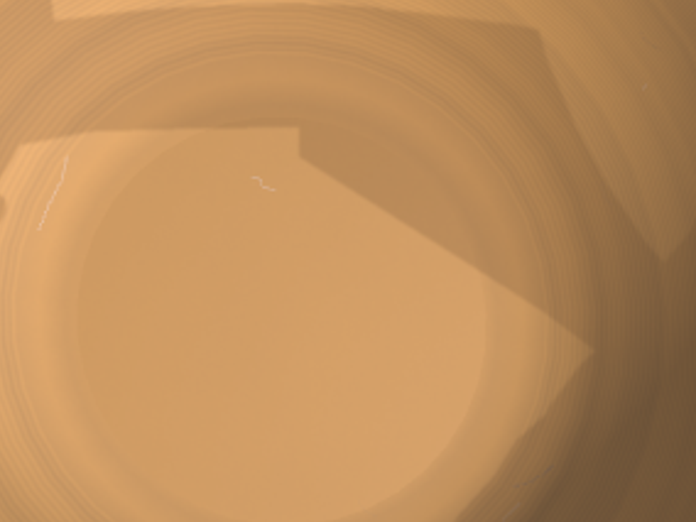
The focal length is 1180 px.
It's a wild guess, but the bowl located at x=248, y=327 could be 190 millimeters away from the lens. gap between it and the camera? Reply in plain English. The distance from the camera to the bowl located at x=248, y=327 is 185 millimeters.
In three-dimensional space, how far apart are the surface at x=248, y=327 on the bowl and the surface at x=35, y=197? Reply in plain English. Straight-line distance, the surface at x=248, y=327 on the bowl to the surface at x=35, y=197: 37 millimeters.
